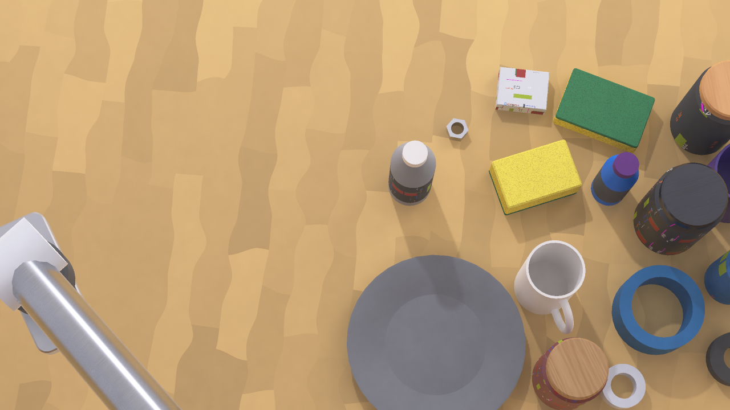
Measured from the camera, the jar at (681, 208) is 5 feet away.
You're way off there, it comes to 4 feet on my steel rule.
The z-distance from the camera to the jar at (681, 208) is 4 feet.
